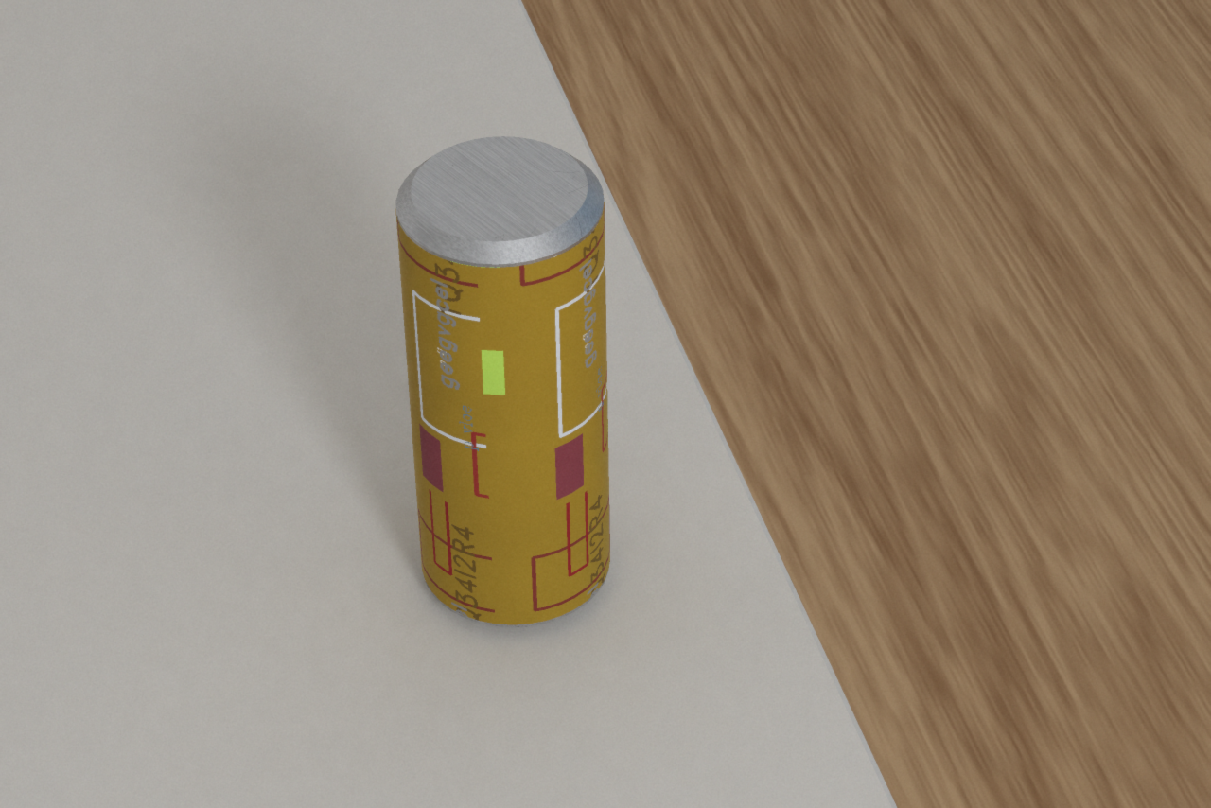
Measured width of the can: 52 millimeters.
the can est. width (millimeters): 52
